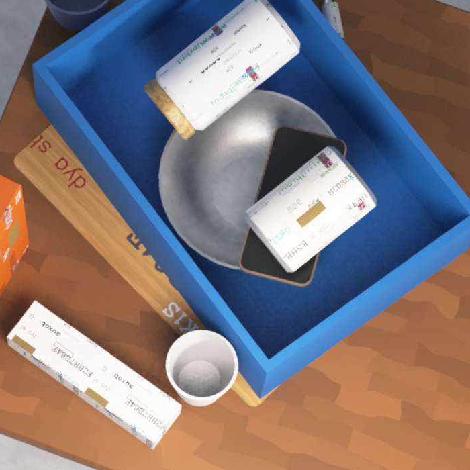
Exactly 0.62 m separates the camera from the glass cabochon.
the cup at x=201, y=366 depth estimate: 2.5 m
